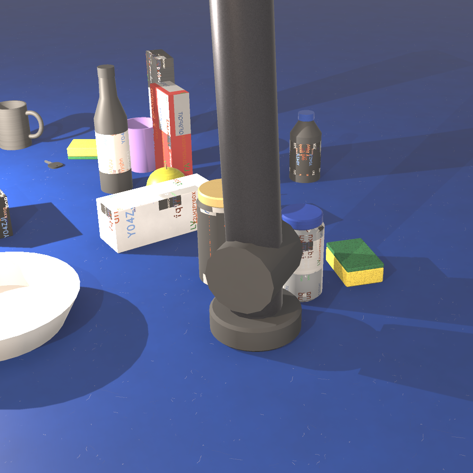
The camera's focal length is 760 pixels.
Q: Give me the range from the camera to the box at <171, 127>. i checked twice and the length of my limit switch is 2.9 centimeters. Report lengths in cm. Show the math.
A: Actual size ≈ 16.0 cm
Edges: (168, 81), (174, 168)
Apparent size = sqrt((174 - 168)^2 + (168 - 81)^2) = 87 px
Depth = focal length * actual size / apparent size = 760 * 16.0 / 87 = 139.8 cm
